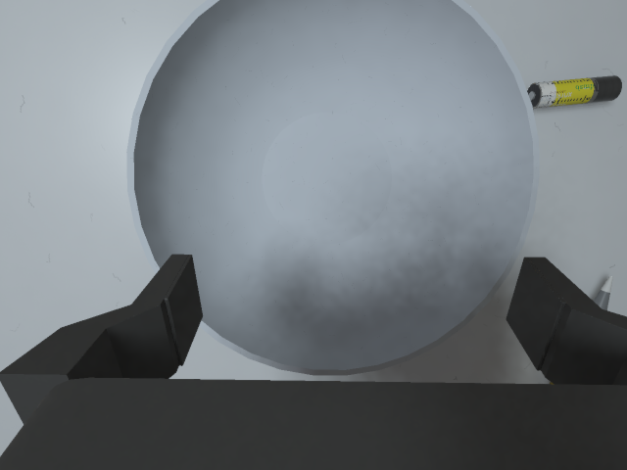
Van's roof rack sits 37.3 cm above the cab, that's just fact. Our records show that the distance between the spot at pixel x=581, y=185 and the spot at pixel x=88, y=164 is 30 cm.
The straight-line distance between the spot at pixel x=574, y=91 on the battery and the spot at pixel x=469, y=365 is 18.1 cm.
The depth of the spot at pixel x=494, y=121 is 20.2 cm.
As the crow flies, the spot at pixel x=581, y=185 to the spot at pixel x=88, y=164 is 30 cm.
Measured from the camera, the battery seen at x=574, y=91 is 22.8 cm away.
